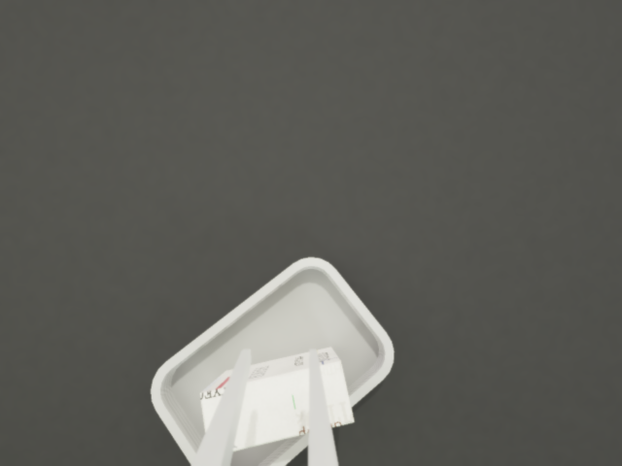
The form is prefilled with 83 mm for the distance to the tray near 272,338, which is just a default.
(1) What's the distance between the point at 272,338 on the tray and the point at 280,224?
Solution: roughly 75 mm
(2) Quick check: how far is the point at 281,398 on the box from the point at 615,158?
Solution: They're about 286 mm apart.
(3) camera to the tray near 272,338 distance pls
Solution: 219 mm, roughly.
